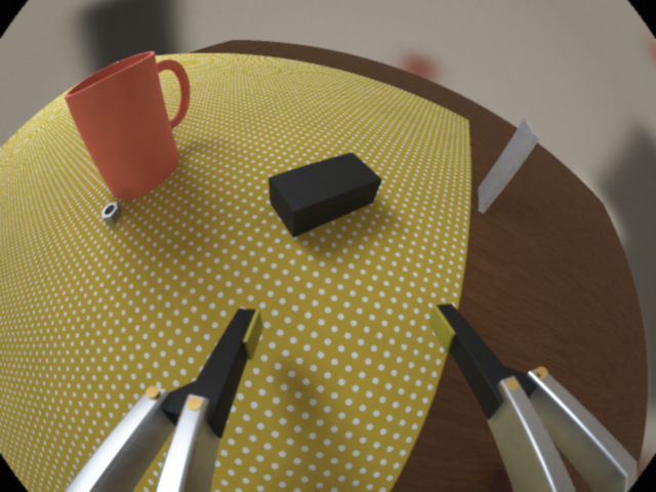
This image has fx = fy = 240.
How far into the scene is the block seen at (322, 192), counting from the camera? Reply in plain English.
The block seen at (322, 192) sits 5.7in from the camera.
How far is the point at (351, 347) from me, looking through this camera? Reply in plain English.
The point at (351, 347) sits 4.8in from the camera.
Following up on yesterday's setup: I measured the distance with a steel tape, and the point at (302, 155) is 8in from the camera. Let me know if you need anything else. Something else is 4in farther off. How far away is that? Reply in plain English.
That comes to 12in.
